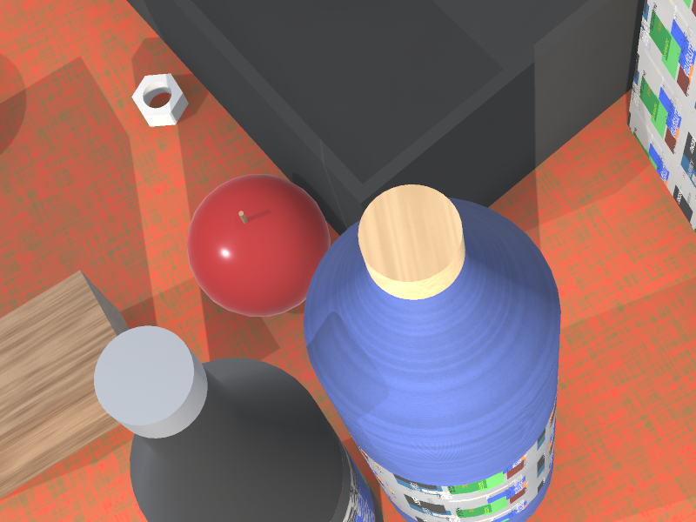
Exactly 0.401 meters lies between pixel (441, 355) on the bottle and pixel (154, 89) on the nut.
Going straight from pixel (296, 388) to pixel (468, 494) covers 0.091 meters.
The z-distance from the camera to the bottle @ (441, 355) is 0.419 meters.
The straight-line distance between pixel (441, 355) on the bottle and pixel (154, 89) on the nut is 0.401 meters.
